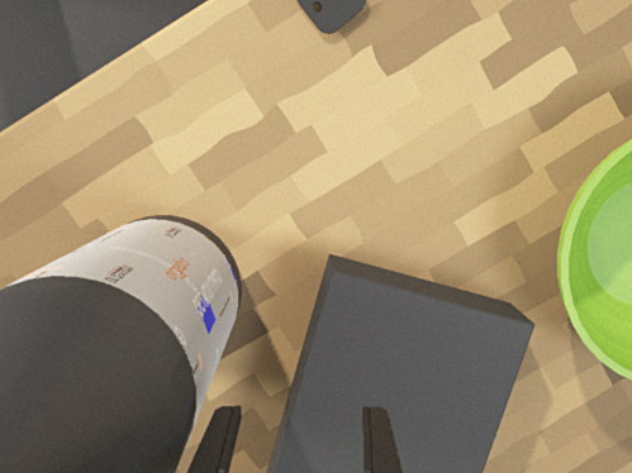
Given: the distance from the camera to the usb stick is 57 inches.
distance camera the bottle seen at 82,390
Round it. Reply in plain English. Along the camera's viewing axis, the bottle seen at 82,390 is 5 inches out.
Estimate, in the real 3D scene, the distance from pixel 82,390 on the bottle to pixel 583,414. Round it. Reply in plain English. The direct distance between pixel 82,390 on the bottle and pixel 583,414 works out to 10 inches.
